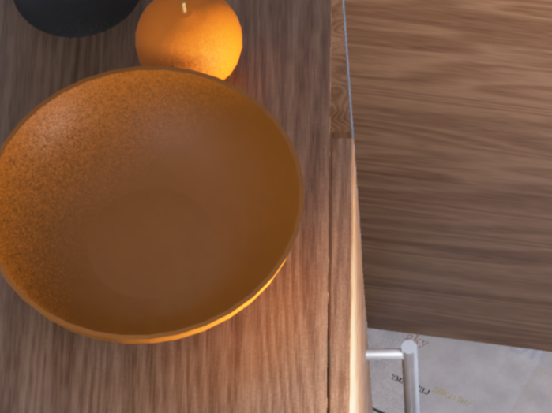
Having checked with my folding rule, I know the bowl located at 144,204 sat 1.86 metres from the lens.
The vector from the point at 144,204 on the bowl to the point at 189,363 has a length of 0.12 metres.
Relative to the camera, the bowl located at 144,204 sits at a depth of 1.86 metres.
